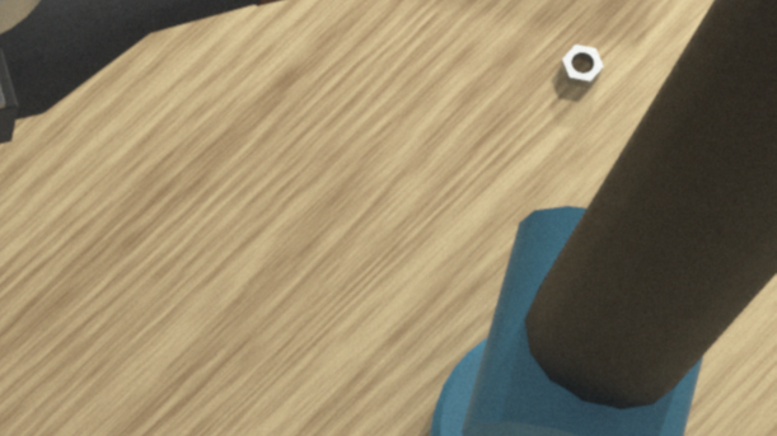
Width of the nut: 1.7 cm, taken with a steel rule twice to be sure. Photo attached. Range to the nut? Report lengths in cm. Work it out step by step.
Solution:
Real size: about 1.7 cm (your figure)
Endpoints: (562, 62), (601, 70)
Size in the image = sqrt((601 - 562)^2 + (70 - 62)^2) = 40 px
Focal length: about 2620 px
Depth = focal length * real size / size in the image = 2620 * 1.7 / 40 = 111.3 cm
